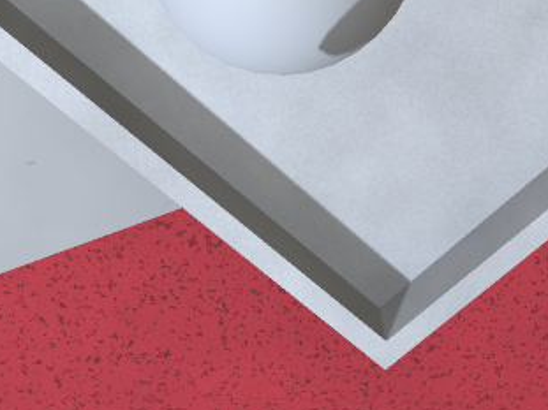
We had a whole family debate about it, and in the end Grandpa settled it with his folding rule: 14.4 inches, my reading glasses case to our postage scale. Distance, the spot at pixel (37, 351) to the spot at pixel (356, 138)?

4.5 inches

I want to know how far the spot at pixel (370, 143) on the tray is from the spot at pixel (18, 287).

4.3 inches

